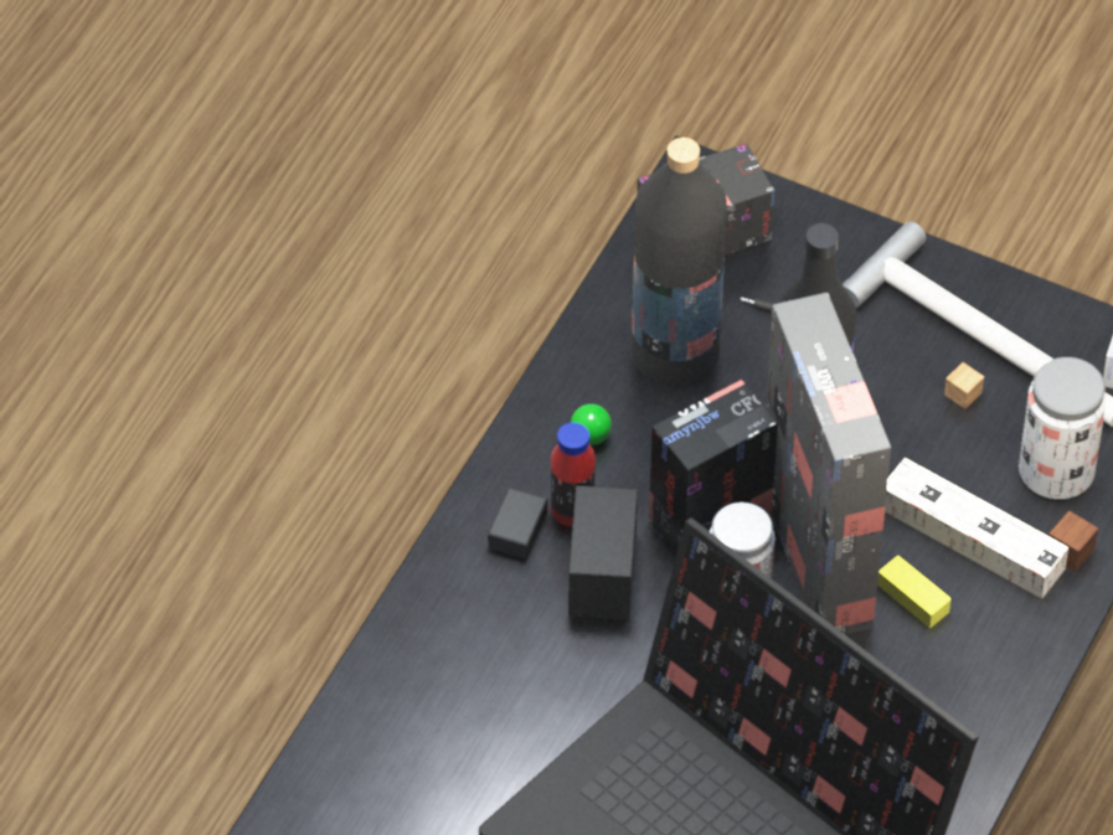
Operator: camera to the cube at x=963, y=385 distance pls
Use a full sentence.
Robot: The distance between the lens and the cube at x=963, y=385 is 4.86 m.
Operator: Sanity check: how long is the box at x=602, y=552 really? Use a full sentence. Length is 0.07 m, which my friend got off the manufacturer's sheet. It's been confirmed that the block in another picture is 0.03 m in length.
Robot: The true length of the box at x=602, y=552, not its pixel size, is 0.07 m.
